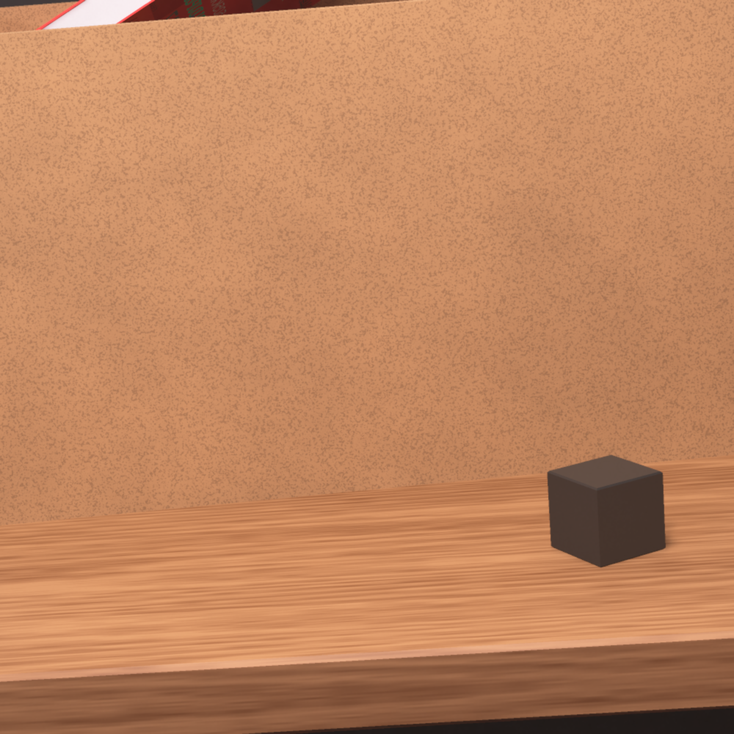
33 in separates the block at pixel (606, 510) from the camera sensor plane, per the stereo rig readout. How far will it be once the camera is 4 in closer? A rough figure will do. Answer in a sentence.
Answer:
It works out to 29 in.
